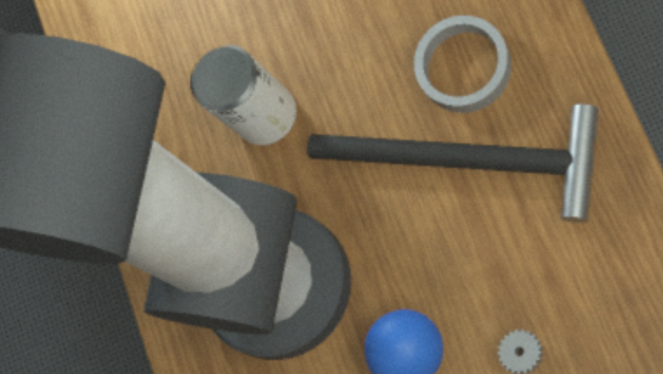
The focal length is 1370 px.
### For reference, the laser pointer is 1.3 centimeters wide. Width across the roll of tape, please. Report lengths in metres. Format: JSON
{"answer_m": 0.09}

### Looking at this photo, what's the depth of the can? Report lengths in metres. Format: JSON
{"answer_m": 1.26}

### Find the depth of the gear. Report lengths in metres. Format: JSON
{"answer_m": 1.26}

